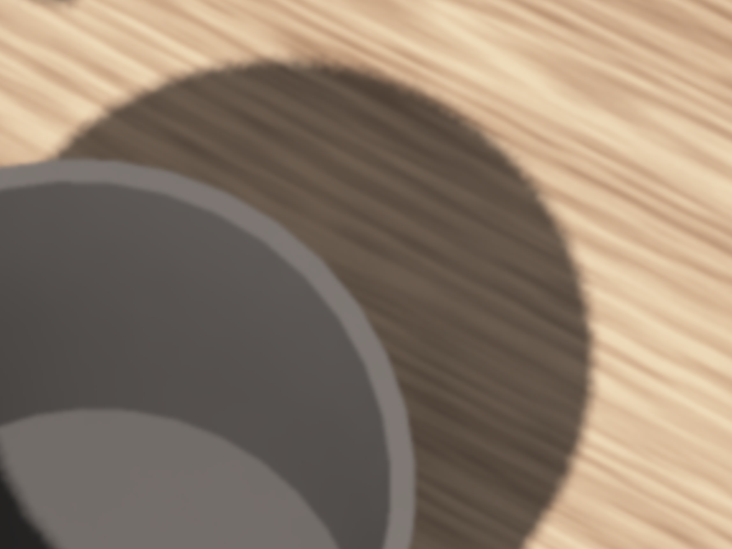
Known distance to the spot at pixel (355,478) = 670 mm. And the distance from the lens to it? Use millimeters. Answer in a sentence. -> The spot at pixel (355,478) sits 670 mm from the camera.
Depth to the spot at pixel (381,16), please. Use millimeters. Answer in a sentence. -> The distance from the camera to the spot at pixel (381,16) is 746 mm.
